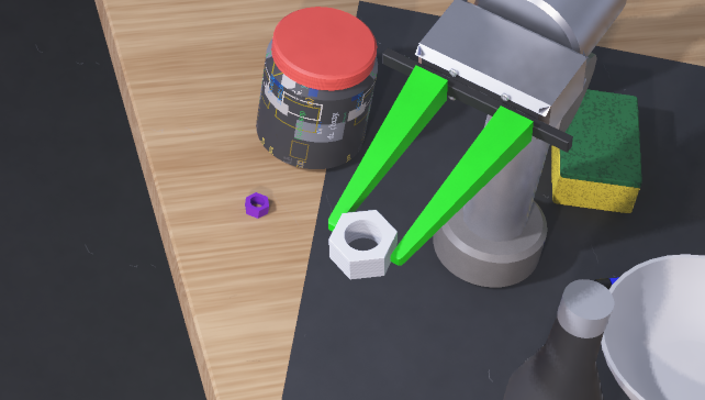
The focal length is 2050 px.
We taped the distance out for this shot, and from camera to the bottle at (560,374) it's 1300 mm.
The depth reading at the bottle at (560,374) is 1300 mm.
